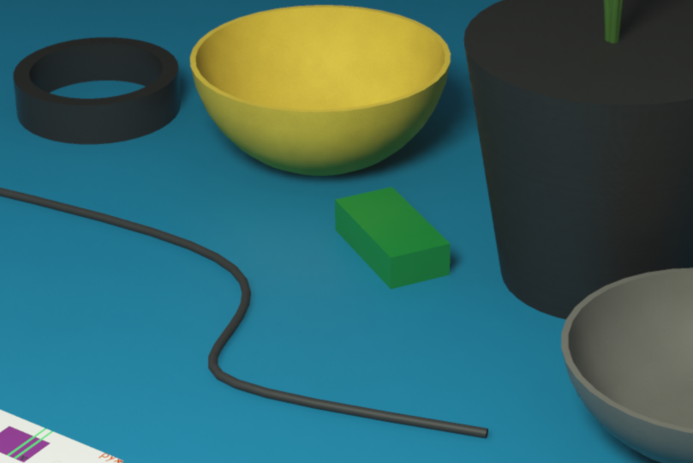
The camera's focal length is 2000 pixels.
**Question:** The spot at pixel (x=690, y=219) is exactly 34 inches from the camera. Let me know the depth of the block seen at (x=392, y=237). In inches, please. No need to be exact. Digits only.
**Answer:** 36

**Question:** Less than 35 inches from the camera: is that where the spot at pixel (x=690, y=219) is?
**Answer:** Yes

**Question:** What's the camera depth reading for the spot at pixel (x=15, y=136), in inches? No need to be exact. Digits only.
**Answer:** 42

